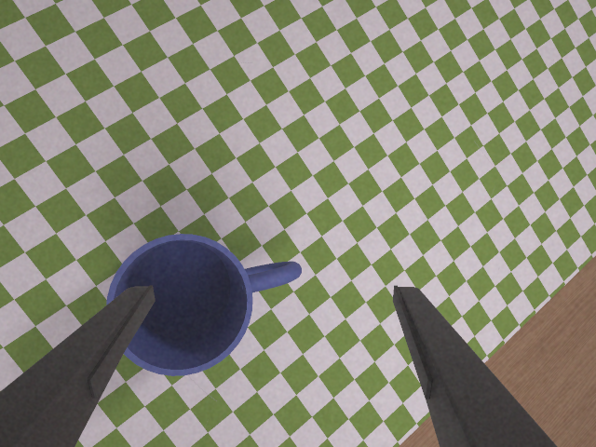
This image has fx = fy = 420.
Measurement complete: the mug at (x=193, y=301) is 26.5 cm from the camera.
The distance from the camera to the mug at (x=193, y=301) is 26.5 cm.
